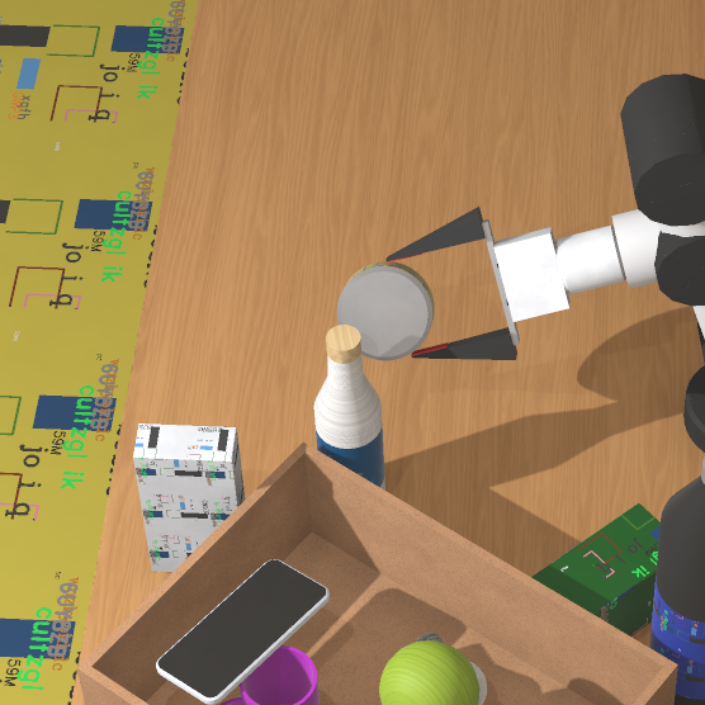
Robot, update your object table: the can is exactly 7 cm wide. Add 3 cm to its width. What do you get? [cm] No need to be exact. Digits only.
10
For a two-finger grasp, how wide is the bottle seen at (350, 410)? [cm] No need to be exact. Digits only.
6
